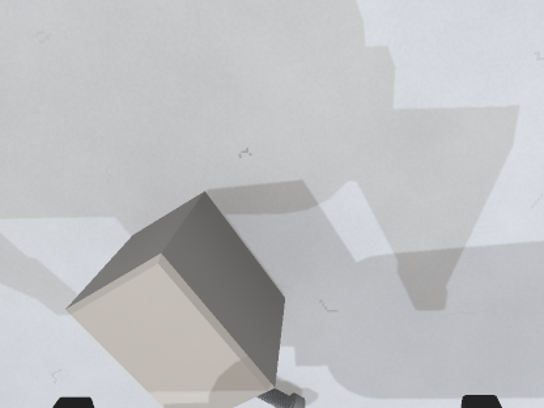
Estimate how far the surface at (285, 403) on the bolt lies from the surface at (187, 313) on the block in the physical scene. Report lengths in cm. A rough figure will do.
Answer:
approximately 7 centimeters
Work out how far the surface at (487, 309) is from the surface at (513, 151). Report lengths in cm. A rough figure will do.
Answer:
approximately 5 centimeters
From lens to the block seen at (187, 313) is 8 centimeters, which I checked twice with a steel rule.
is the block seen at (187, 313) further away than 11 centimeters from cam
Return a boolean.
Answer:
false
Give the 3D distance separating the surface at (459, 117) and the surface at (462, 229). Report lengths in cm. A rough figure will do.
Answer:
approximately 3 centimeters
